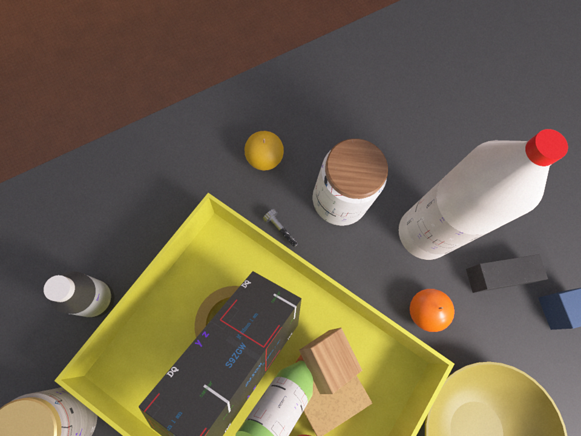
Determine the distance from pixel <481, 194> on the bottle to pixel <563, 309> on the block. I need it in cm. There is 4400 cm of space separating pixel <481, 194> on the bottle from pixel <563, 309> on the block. Roughly 30 cm. The 4400 cm figure must have the wrong number or unit.
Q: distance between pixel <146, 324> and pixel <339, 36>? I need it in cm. 59.3 cm
